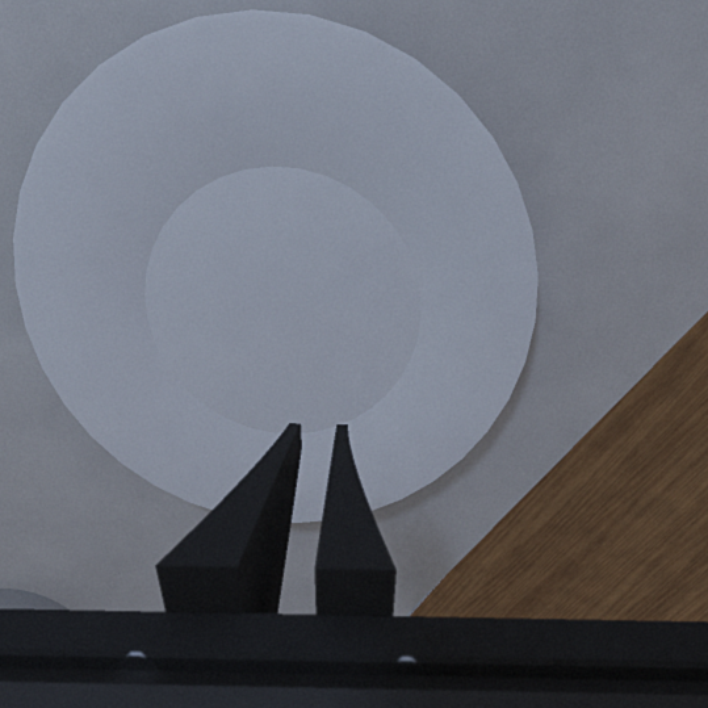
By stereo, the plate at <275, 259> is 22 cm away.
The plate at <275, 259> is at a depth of 22 cm.
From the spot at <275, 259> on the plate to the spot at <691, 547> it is 171.2 cm.
